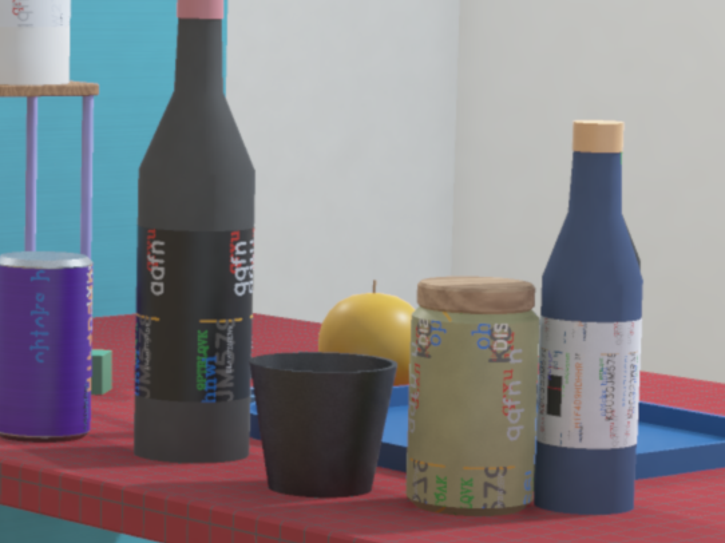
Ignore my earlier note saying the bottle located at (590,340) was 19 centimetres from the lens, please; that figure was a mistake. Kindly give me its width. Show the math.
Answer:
Distance ≈ 176.2 cm
Edges: (541, 315), (641, 319)
Size in the image = √((641 − 541)² + (319 − 315)²) = 100 px
Focal length ≈ 2980 px
Actual size = distance × size in the image ÷ focal length = 176.2 × 100 ÷ 2980 = 5.9 cm
